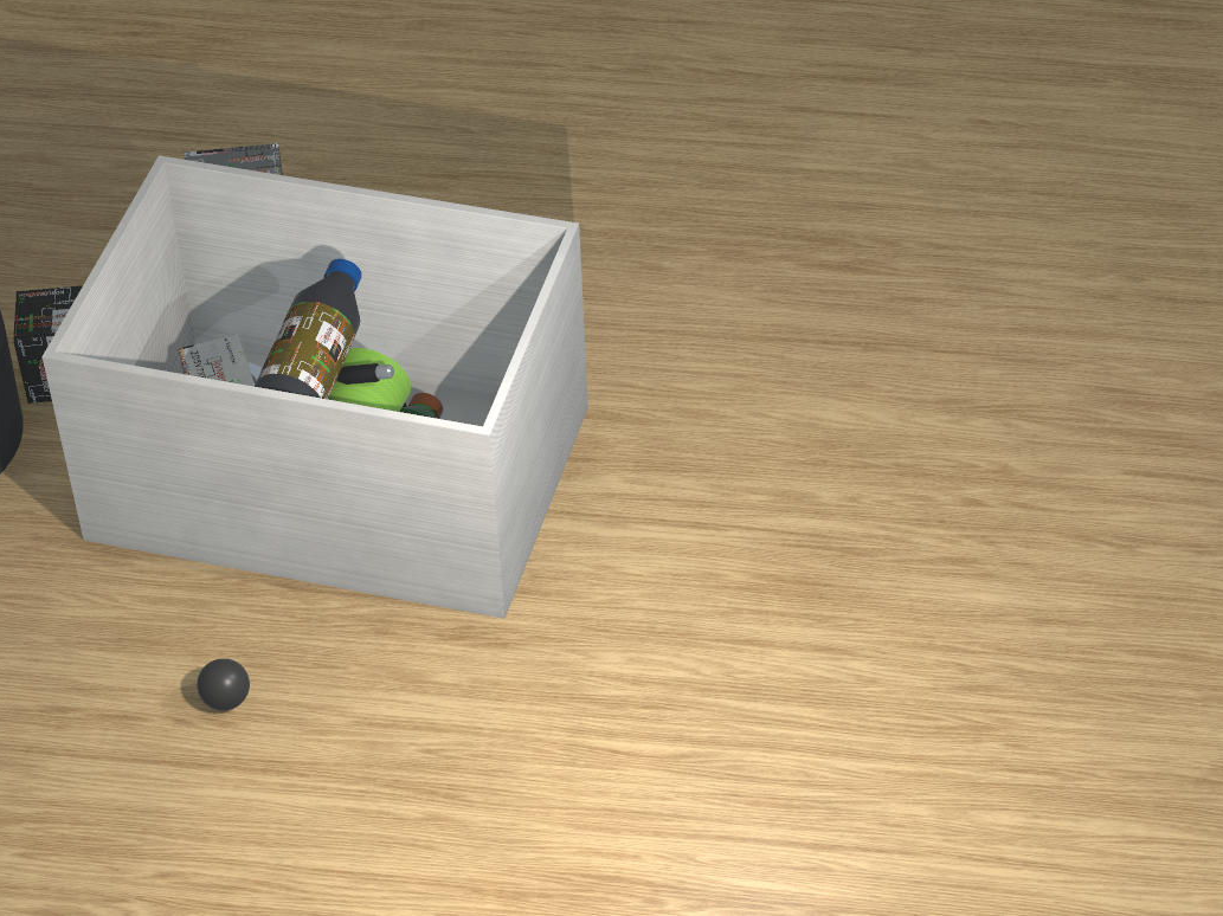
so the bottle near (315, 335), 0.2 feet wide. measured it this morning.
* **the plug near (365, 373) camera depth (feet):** 8.7
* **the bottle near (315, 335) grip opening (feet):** 0.2
